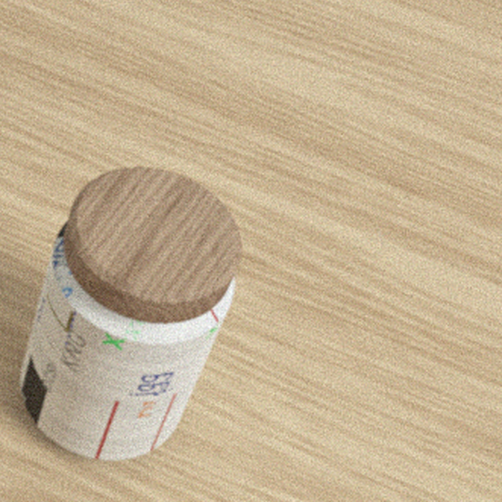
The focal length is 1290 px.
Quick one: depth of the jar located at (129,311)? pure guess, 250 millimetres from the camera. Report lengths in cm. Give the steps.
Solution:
Actual span: about 5.7 cm
Edges: (46, 279), (209, 348)
Apparent span = sqrt((209 - 46)^2 + (348 - 279)^2) = 177 px
Distance = focal length * actual span / apparent span = 1290 * 5.7 / 177 = 41.5 cm
